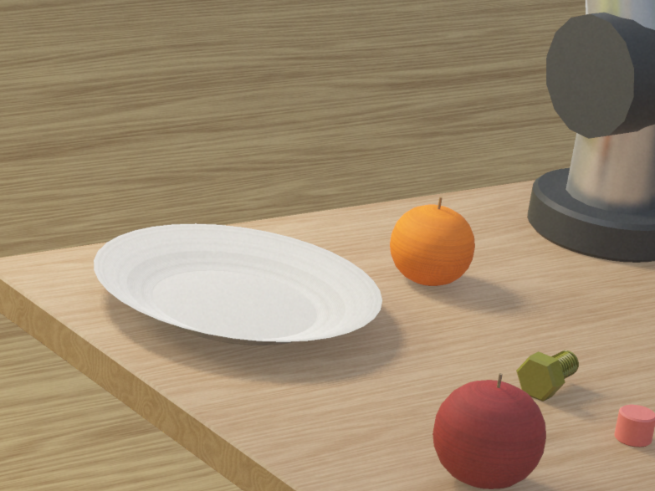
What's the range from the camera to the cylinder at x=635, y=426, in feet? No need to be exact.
7 ft.
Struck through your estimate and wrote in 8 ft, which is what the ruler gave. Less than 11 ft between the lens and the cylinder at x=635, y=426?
Yes.
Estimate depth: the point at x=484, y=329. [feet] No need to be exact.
9 ft.
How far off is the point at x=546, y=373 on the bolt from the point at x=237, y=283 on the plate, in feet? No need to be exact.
1 ft.
